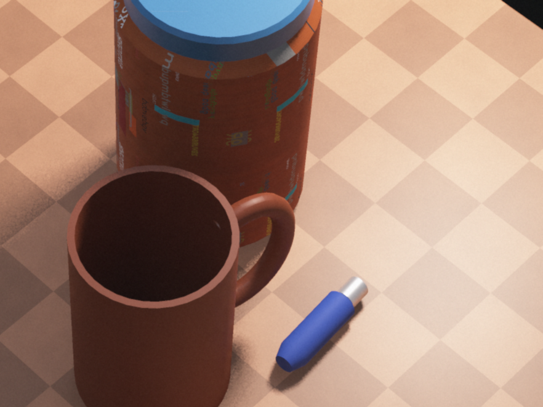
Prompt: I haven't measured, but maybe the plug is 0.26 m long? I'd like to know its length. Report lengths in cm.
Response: ~5.6 centimeters

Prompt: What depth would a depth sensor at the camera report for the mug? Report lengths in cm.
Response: ~90.3 centimeters

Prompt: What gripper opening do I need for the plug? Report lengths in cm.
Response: ~1.4 centimeters

